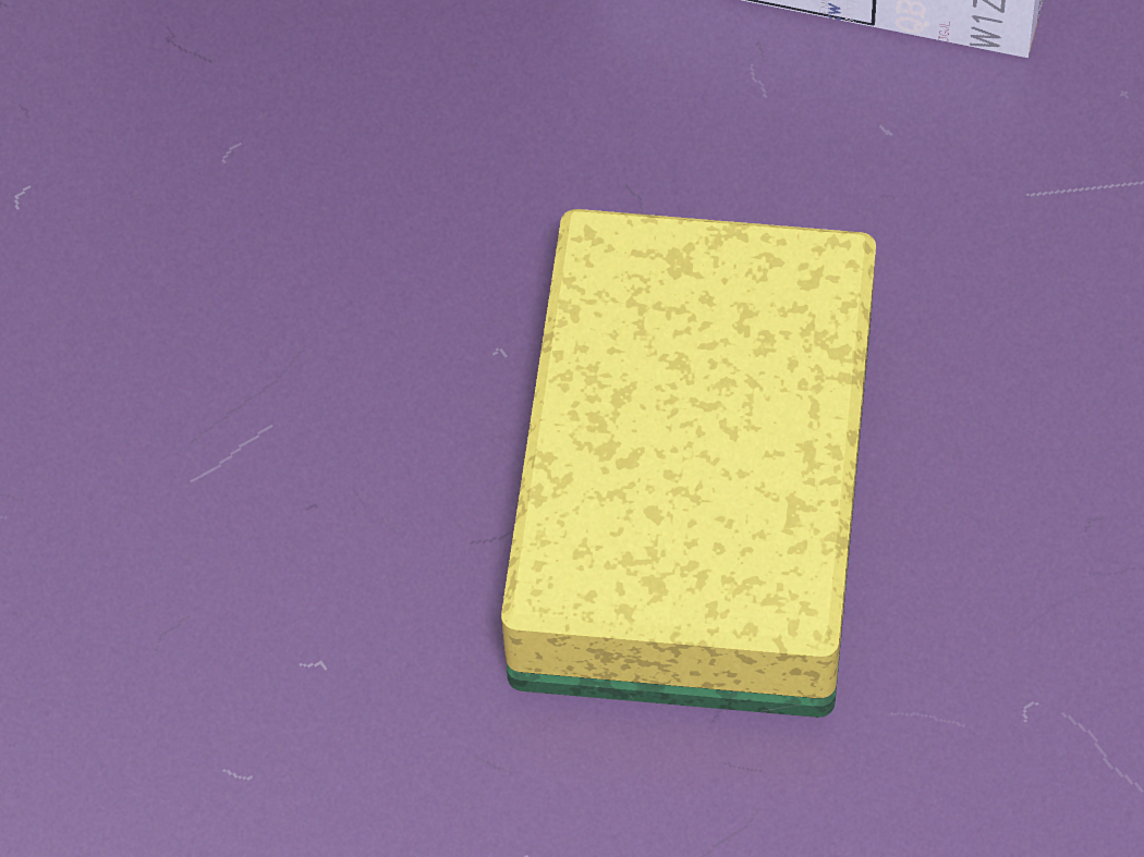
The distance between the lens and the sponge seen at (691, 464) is 0.639 meters.
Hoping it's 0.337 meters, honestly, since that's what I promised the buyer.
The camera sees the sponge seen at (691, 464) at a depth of 0.639 meters.
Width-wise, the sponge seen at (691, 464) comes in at 0.057 meters.
